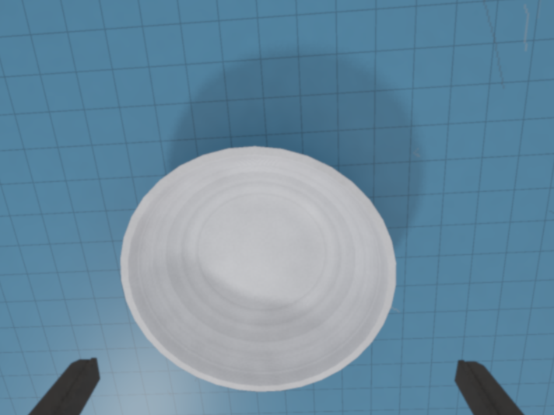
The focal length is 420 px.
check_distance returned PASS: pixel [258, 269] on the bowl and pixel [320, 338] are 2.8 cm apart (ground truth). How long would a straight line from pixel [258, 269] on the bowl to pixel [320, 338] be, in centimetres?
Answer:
2.8 cm.
